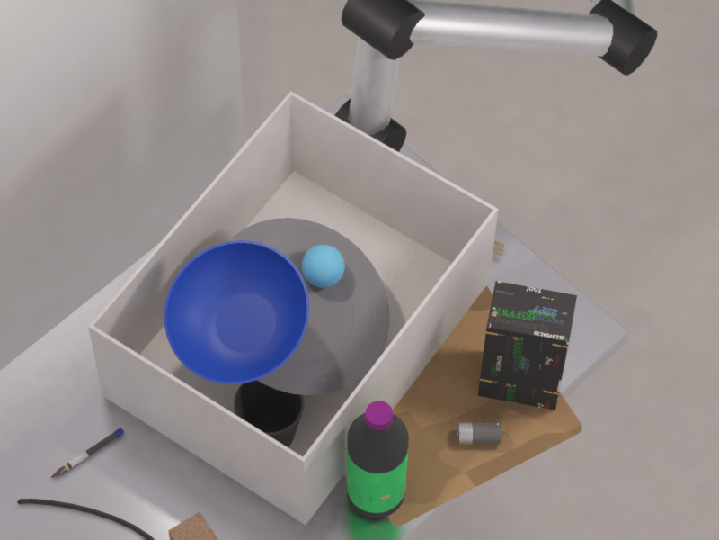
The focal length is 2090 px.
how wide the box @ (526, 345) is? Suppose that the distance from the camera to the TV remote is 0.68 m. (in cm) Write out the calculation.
Distance ≈ 240.0 cm
Edges: (485, 338), (566, 352)
Size in pixels = √((566 - 485)² + (352 - 338)²) = 82 px
True size = distance · size in pixels / focal length = 240.0 · 82 / 2090 = 9.4 cm
